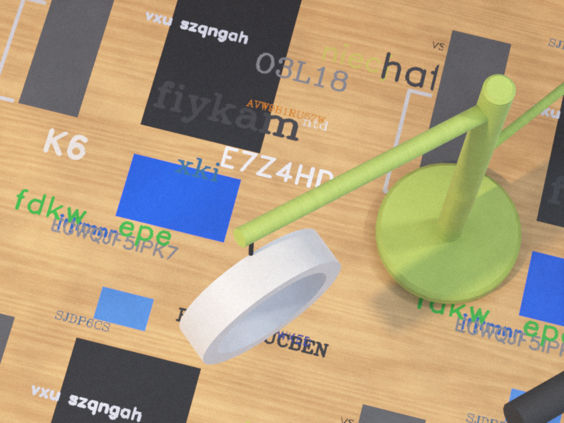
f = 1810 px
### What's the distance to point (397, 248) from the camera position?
124 cm

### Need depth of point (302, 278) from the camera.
107 cm

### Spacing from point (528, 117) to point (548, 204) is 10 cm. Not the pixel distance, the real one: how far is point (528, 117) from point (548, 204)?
10 cm

